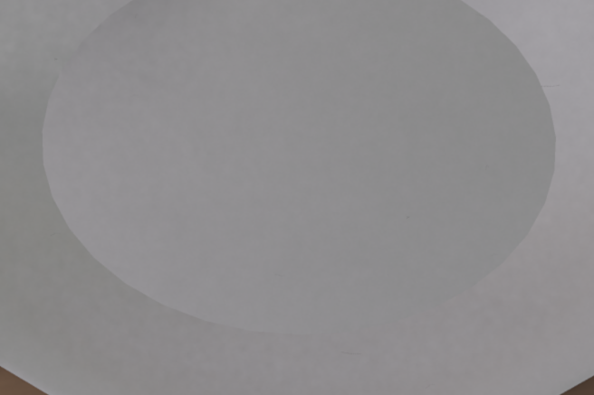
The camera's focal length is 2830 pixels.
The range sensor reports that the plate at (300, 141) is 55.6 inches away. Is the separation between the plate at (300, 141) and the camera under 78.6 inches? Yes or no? yes
